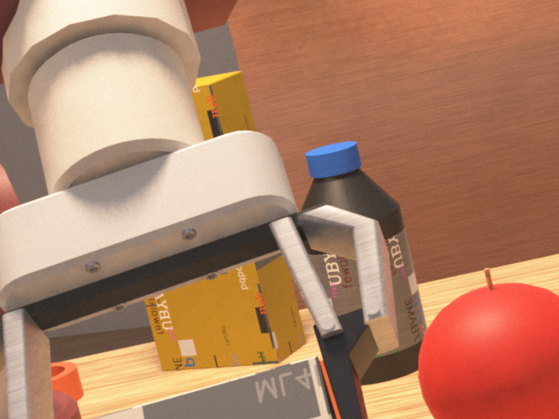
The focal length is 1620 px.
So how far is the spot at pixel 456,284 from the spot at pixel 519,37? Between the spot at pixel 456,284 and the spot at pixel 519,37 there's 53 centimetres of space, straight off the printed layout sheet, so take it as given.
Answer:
53 centimetres
